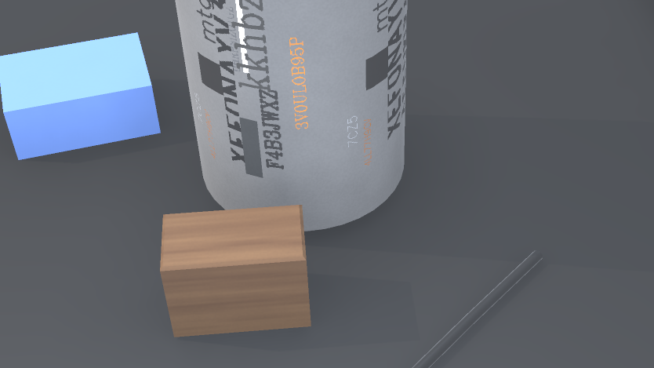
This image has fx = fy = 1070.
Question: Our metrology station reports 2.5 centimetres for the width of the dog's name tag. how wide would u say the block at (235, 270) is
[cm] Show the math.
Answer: Distance ≈ 30.5 cm
Endpoints: (161, 276), (306, 265)
Size in pixels = √((306 − 161)² + (276 − 265)²) = 145 px
Physical size = distance × size in pixels / focal length = 30.5 × 145 / 1070 = 4.1 cm
